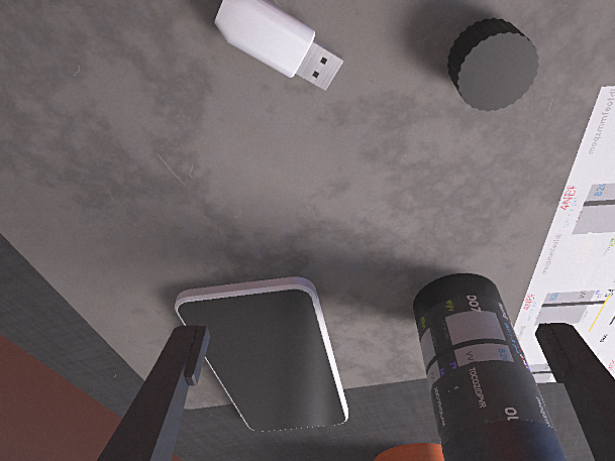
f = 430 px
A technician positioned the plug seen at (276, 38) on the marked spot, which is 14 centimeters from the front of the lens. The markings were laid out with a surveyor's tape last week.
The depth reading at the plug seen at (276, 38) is 14 centimeters.
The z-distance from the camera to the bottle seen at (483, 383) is 18 centimeters.
